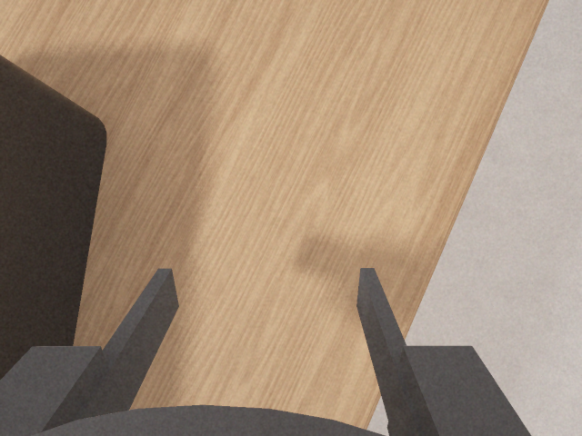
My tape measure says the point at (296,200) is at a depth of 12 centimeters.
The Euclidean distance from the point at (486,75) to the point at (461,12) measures 3 centimeters.
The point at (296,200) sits 12 centimeters from the camera.
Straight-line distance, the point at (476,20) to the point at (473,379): 13 centimeters.
